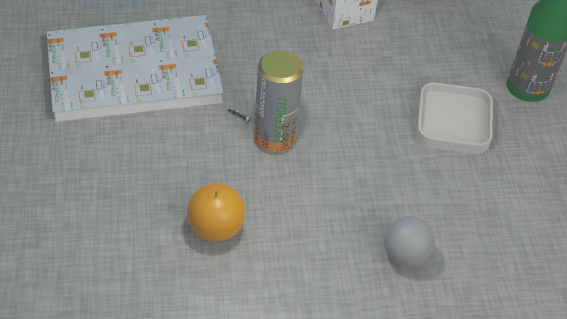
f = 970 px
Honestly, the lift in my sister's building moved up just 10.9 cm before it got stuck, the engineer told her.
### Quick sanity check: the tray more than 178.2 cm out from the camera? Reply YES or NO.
NO

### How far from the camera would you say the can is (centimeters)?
That's 113.8 cm.

